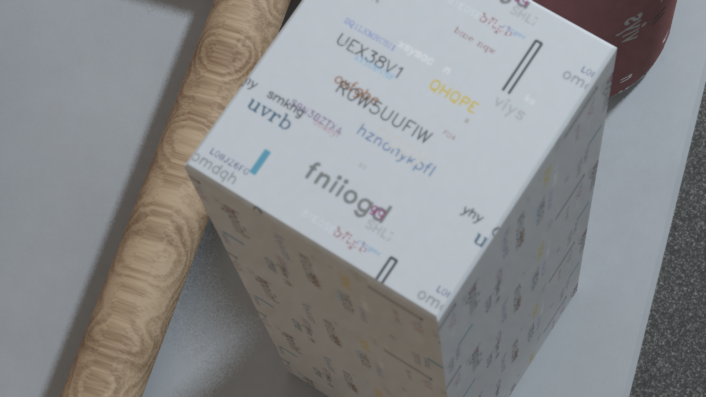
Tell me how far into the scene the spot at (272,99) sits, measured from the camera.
The spot at (272,99) sits 38 cm from the camera.
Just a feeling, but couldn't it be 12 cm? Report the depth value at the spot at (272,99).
The spot at (272,99) has a depth from the camera of 38 cm.
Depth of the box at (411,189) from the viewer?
The scene depth at the box at (411,189) is 37 cm.
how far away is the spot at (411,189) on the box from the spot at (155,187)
As the crow flies, the spot at (411,189) on the box to the spot at (155,187) is 21 cm.
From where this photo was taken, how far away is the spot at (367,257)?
The spot at (367,257) is at a depth of 37 cm.
